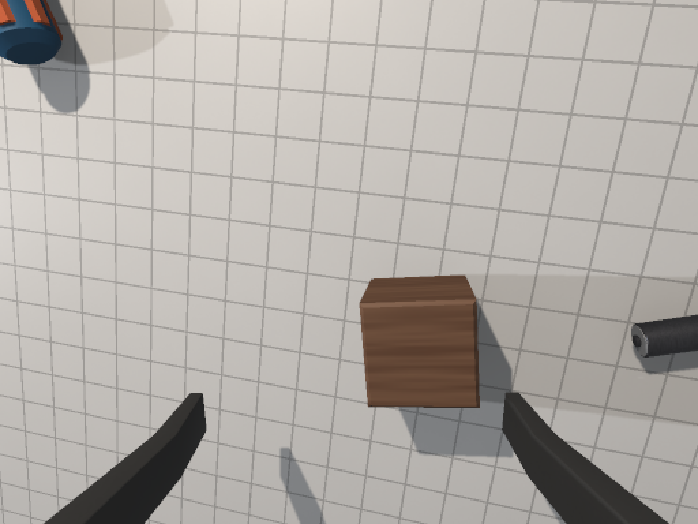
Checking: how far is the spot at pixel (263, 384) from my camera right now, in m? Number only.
0.159
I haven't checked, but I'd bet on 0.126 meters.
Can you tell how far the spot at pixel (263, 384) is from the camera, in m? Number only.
0.159
